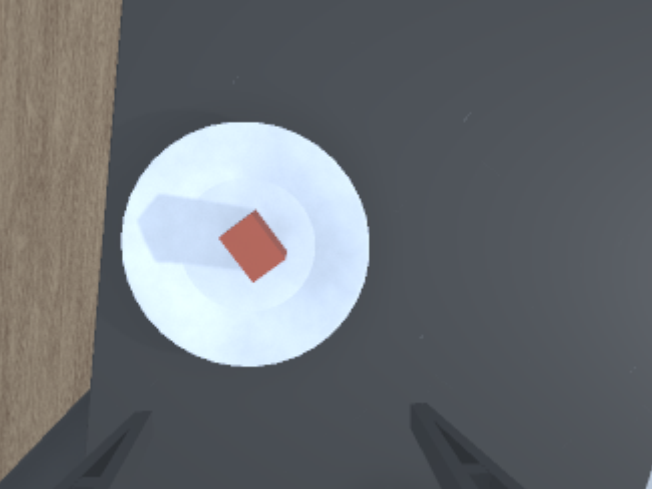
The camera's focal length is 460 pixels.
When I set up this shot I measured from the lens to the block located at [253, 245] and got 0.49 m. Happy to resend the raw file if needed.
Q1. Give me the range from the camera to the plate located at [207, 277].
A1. 0.55 m

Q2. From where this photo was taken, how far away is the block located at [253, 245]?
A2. 0.49 m

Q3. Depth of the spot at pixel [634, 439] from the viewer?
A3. 0.62 m

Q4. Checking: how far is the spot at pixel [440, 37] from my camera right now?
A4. 0.53 m

